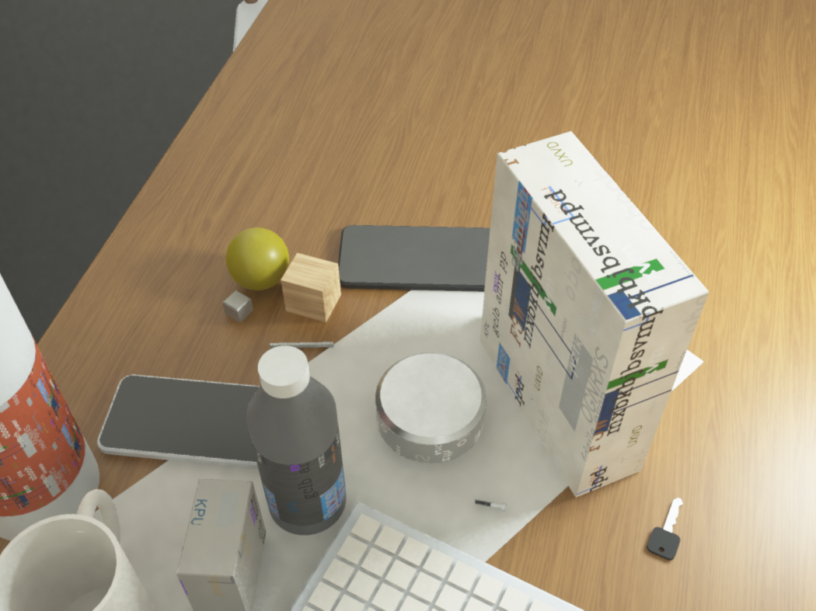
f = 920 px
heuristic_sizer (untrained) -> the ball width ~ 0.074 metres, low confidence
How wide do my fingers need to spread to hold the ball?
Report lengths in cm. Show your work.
Distance: about 78.2 cm
Edges: (229, 245), (284, 272)
Span in pixels = sqrt((284 - 229)^2 + (272 - 245)^2) = 61 px
Real span = distance * span in pixels / focal length = 78.2 * 61 / 920 = 5.2 cm
